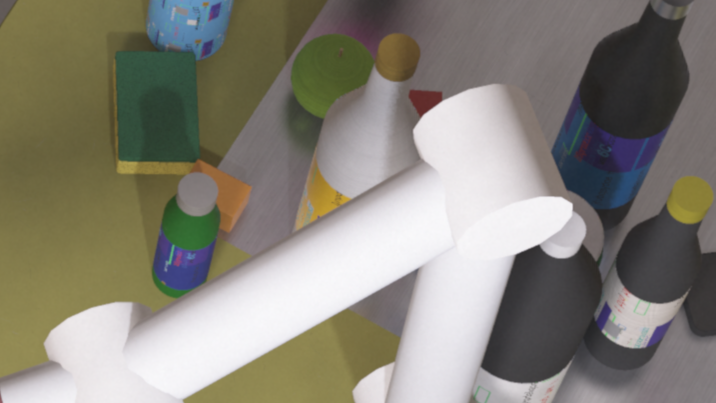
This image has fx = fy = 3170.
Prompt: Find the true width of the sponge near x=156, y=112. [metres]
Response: 0.07 m

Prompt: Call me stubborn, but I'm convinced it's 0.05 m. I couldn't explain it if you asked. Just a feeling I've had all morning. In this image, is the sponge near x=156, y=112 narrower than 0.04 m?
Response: Nope.

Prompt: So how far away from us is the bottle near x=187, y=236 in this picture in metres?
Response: About 2.38 m.

